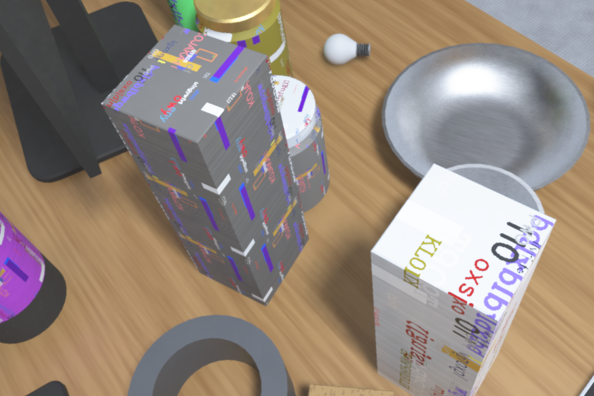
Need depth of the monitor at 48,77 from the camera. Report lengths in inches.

14.6 inches

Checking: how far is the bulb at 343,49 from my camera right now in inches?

24.1 inches

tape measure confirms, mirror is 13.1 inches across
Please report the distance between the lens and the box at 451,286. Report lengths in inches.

11 inches

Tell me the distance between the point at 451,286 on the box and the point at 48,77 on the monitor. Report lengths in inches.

10.4 inches

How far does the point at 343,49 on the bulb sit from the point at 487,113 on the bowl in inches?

6.1 inches

